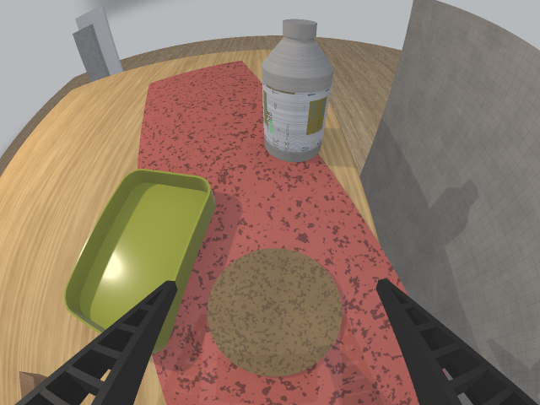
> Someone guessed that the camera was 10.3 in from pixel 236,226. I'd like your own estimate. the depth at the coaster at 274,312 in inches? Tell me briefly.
The depth of the coaster at 274,312 is 6.2 in.
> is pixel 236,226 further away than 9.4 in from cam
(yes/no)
No
